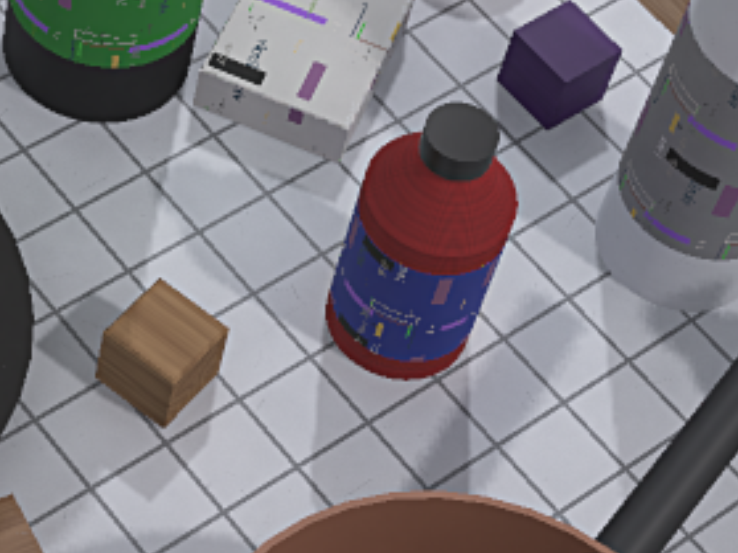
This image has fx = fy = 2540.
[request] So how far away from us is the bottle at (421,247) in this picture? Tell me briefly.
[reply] The depth of the bottle at (421,247) is 102.1 cm.
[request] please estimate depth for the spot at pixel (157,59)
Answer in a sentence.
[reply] The camera sees the spot at pixel (157,59) at a depth of 112.2 cm.
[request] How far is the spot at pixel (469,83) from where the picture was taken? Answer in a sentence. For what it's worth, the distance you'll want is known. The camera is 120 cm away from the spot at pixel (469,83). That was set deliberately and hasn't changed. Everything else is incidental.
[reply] Along the camera's viewing axis, the spot at pixel (469,83) is 120 cm out.
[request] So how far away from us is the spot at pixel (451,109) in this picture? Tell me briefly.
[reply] The depth at the spot at pixel (451,109) is 101.3 cm.
